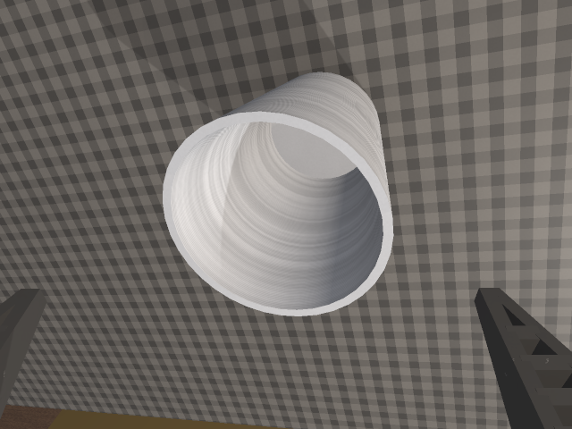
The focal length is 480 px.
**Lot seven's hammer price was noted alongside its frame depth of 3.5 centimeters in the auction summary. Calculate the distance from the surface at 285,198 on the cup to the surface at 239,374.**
Roughly 16.8 centimeters in a straight line.

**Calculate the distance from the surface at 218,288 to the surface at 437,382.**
Roughly 17.9 centimeters in a straight line.

